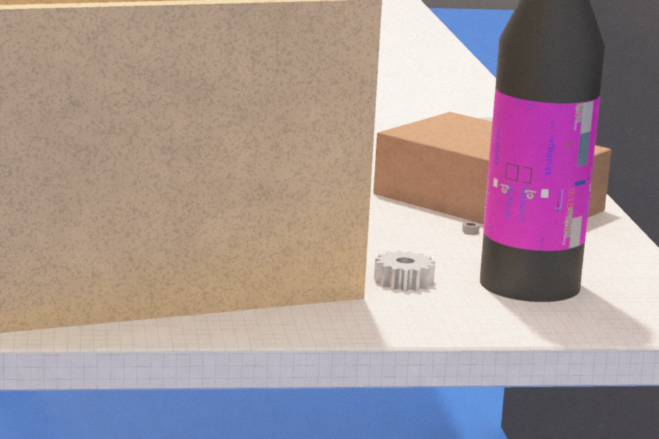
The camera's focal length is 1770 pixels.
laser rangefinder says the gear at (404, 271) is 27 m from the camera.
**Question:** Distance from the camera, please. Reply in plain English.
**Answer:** Roughly 1.302 m. The 27 m figure must have the wrong number or unit.

